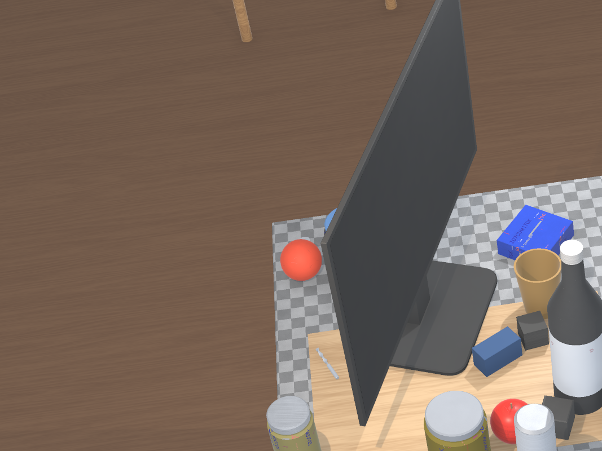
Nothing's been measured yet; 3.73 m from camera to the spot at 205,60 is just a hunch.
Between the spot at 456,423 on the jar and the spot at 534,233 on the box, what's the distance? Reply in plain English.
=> 0.46 m or so.
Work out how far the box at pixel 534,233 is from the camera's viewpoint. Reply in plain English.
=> Approximately 2.5 m.
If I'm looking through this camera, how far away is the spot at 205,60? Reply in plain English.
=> I'd estimate 4.06 m.
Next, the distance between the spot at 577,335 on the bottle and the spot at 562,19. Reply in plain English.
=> ~1.93 m
